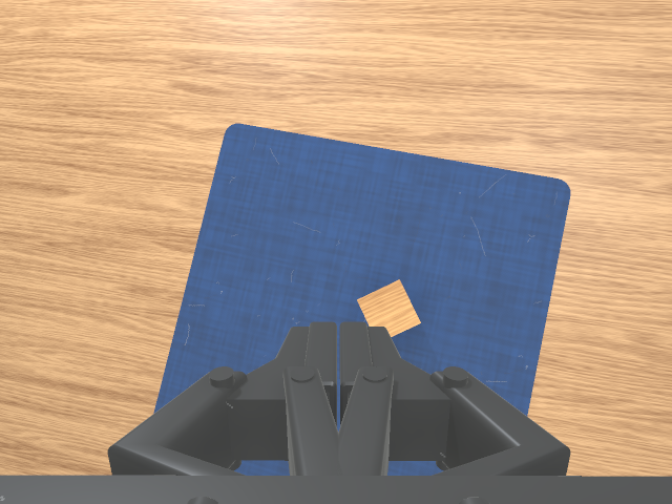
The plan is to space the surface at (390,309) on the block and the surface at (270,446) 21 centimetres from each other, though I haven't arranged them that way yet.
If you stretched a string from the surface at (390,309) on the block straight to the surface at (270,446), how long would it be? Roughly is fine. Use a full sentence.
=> The segment joining the surface at (390,309) on the block and the surface at (270,446) has a length of 29 centimetres.
